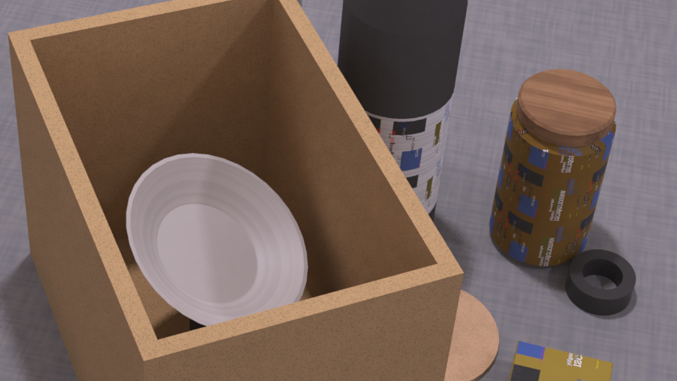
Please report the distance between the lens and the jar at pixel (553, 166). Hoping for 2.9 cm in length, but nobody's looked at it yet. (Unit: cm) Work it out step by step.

Actual span ≈ 15.9 cm
Edges: (527, 263), (575, 71)
Span in the image = √((575 − 527)² + (263 − 71)²) = 198 px
Focal length ≈ 1590 px
Depth = focal length × actual span / span in the image = 1590 × 15.9 / 198 = 127.7 cm
